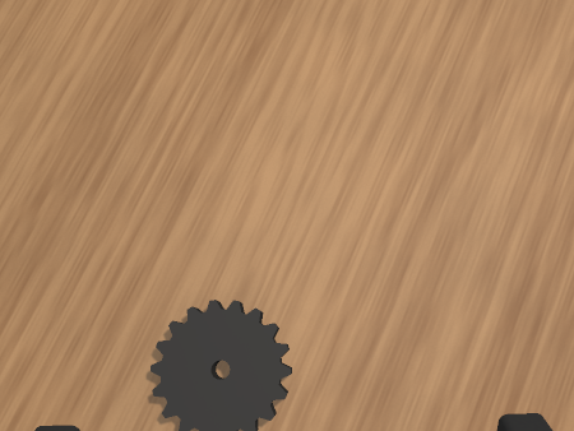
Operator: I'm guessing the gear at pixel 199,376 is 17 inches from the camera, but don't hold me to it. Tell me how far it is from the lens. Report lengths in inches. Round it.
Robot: 8 inches
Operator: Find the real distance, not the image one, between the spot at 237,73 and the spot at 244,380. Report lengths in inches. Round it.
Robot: 5 inches
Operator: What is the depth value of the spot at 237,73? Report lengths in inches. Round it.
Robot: 9 inches
